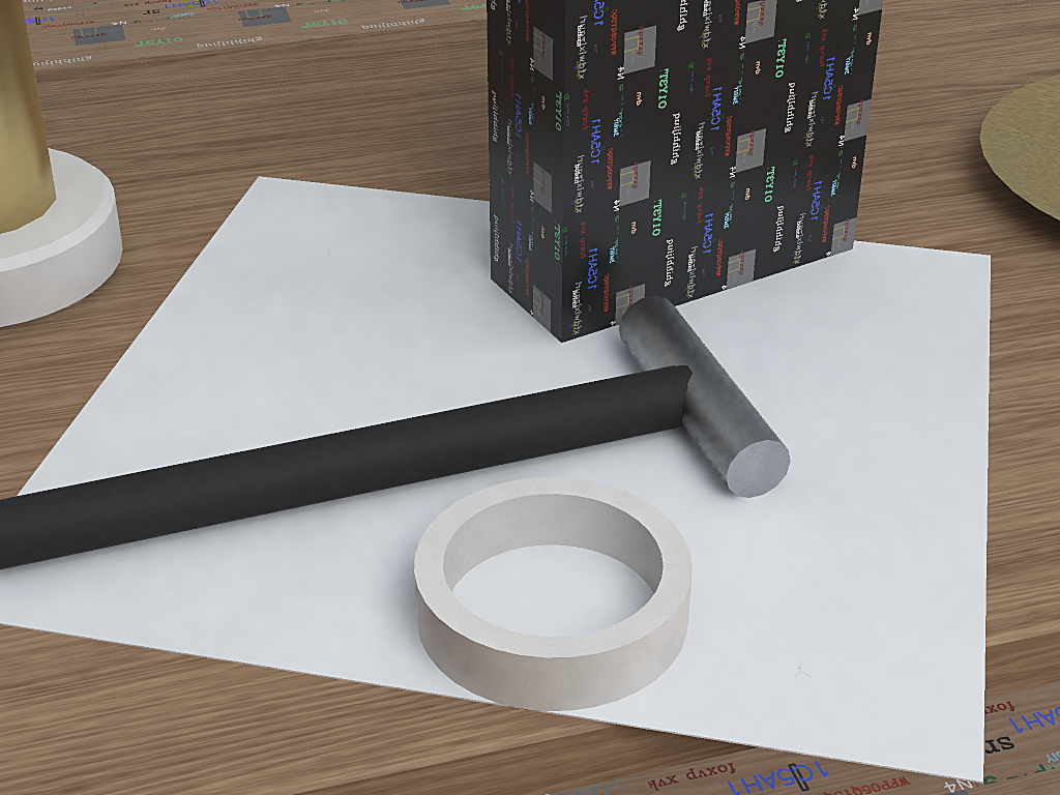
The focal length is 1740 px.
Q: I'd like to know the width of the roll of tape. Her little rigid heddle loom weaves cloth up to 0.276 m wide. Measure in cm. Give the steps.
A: Depth ≈ 58.6 cm
Endpoints: (415, 594), (689, 594)
Size in the image = 689 - 415 = 274 px
Real size = depth × size in the image / focal length = 58.6 × 274 / 1740 = 9.2 cm
